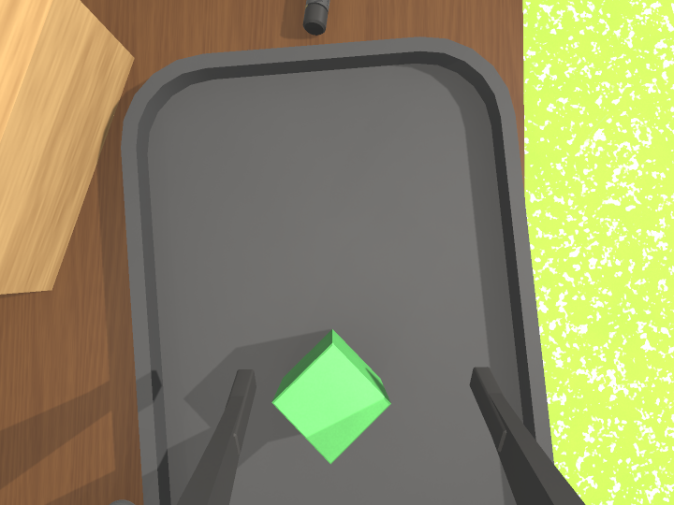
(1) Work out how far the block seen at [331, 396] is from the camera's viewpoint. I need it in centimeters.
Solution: about 13.8 cm
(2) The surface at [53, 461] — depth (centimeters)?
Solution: about 17.1 cm
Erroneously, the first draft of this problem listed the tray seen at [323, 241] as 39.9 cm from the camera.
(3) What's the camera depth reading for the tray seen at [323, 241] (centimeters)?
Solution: about 17.4 cm
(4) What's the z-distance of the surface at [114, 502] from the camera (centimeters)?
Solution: about 16.9 cm
